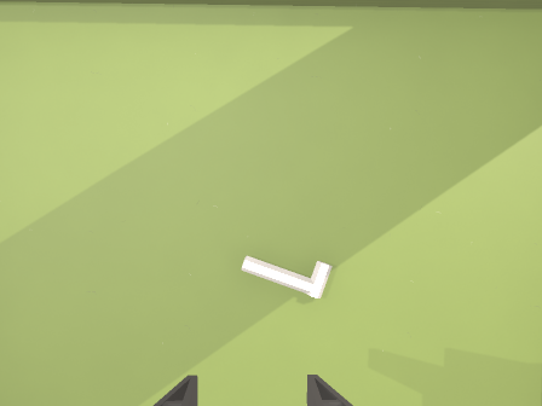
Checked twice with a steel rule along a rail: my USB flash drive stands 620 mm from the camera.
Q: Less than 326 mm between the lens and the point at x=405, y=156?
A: yep
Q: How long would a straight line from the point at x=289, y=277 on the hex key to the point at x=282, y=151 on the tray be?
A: 53 mm
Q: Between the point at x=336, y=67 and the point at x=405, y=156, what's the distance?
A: 48 mm
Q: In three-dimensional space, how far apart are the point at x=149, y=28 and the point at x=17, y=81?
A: 62 mm
